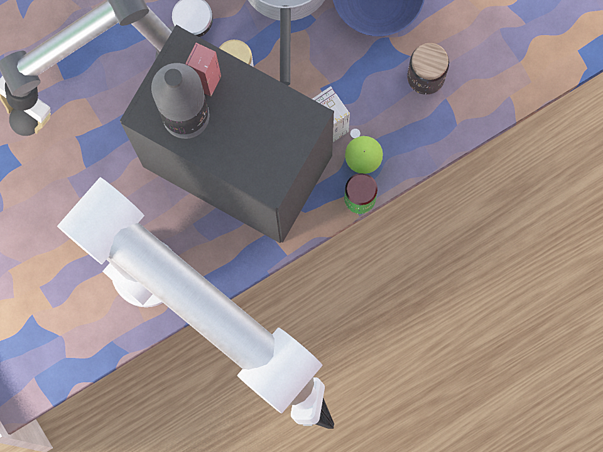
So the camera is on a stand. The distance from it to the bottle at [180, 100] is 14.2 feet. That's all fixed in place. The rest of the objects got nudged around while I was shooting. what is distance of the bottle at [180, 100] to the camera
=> 14.2 feet
